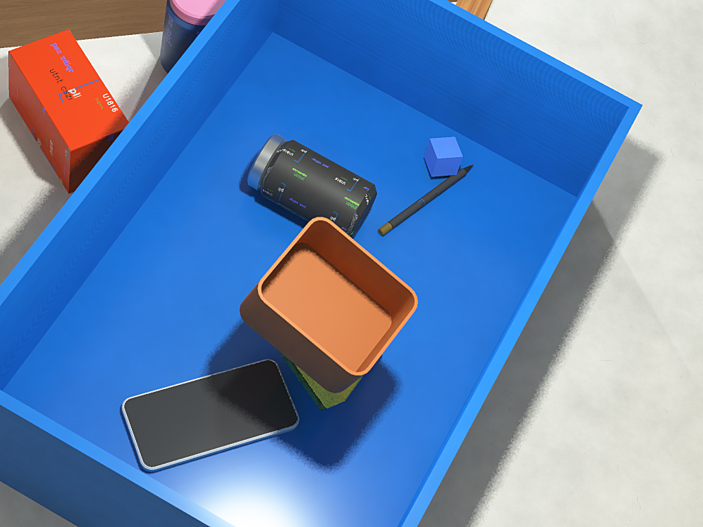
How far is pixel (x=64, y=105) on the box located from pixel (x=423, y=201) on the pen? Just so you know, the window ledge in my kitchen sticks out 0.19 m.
0.38 m.
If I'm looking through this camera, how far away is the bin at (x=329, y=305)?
1.39 m.
